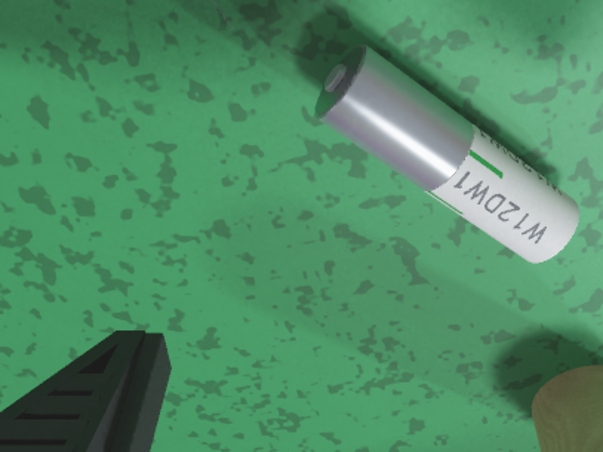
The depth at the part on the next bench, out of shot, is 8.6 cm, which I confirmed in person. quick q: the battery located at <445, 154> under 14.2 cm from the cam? Yep
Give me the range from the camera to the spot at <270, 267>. The z-distance from the camera to the spot at <270, 267> is 15.8 cm.
